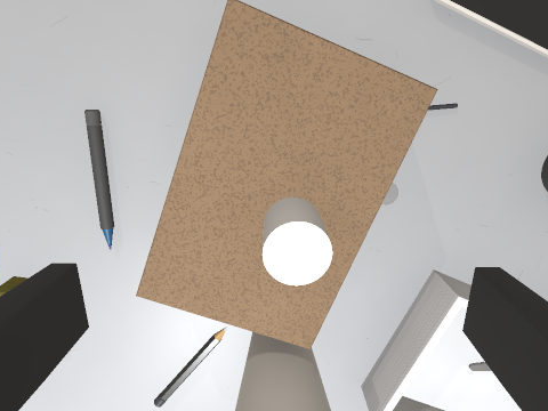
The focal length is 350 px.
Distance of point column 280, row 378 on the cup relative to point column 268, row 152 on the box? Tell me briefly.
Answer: About 14.1 cm.
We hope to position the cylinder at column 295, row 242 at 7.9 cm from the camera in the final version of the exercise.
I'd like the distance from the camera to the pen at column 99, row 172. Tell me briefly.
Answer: 25.9 cm or so.
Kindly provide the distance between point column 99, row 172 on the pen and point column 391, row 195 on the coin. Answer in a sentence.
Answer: I get 21.8 cm.
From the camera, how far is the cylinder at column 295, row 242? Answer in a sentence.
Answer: I'd estimate 17 cm.
